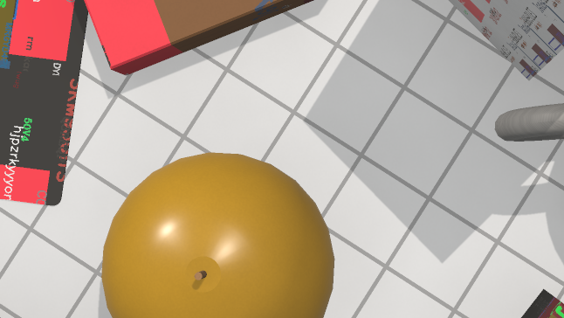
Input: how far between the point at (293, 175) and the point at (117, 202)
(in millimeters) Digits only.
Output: 69
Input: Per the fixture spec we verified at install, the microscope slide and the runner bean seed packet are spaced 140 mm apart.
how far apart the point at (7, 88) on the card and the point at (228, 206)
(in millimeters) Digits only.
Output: 126
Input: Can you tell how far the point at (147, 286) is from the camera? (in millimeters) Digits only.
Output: 464
